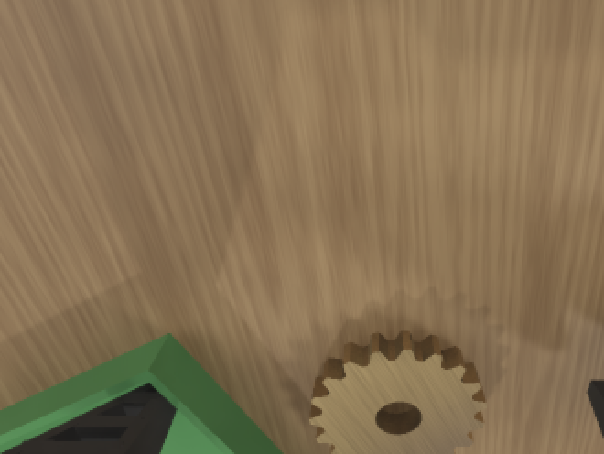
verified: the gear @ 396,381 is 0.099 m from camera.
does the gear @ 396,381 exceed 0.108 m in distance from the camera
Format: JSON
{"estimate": false}
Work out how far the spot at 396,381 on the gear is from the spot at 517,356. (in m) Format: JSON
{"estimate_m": 0.029}
